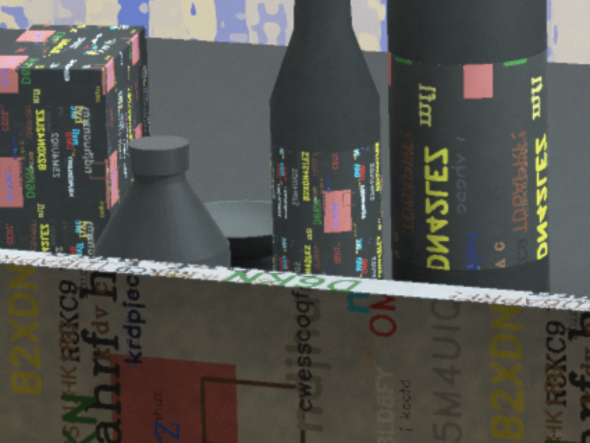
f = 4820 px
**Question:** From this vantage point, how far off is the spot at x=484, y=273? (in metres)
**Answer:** ~2.64m

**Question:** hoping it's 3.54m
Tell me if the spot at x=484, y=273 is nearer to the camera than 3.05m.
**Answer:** yes

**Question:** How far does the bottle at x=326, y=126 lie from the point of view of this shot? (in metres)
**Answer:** ~2.59m

